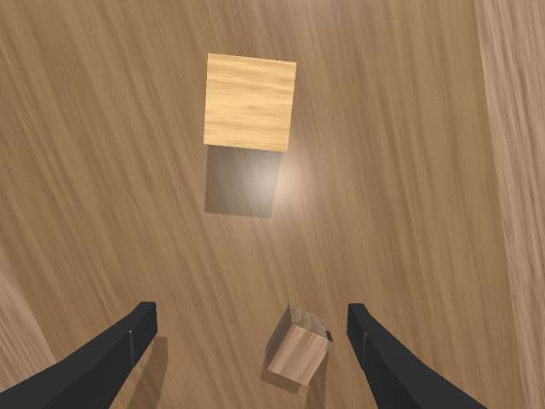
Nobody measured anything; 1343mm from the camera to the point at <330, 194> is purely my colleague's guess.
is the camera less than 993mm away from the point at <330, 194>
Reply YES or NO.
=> YES
